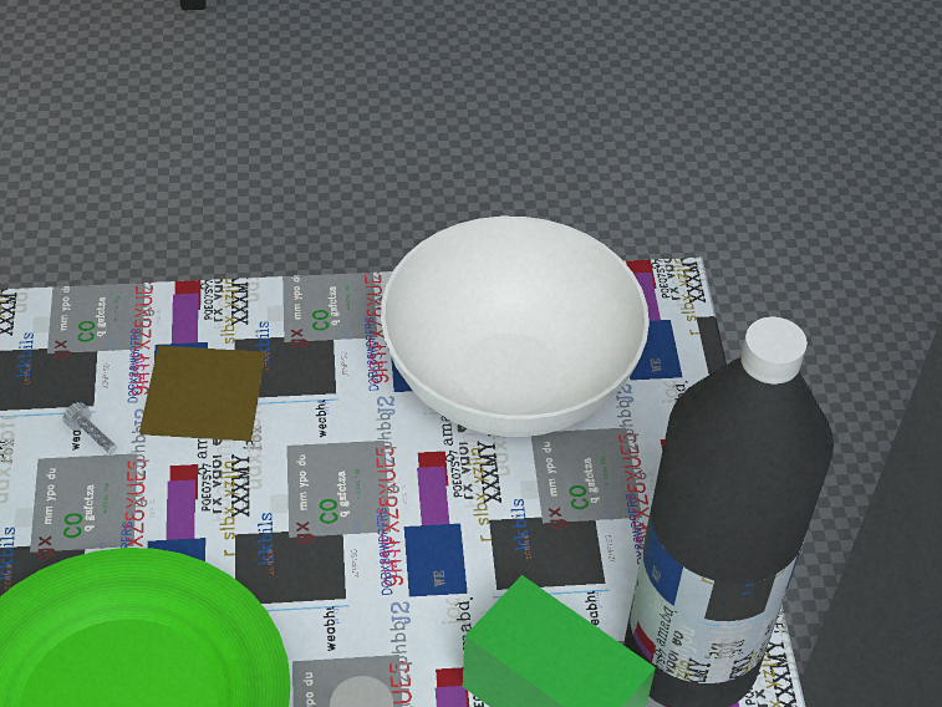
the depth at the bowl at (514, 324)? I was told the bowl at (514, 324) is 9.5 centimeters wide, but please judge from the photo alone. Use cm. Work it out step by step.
True size ≈ 18.4 cm
Edges: (382, 326), (647, 326)
Apparent size = 647 − 382 = 265 px
Focal length ≈ 1650 px
Depth = focal length × true size / apparent size = 1650 × 18.4 / 265 = 114.6 cm
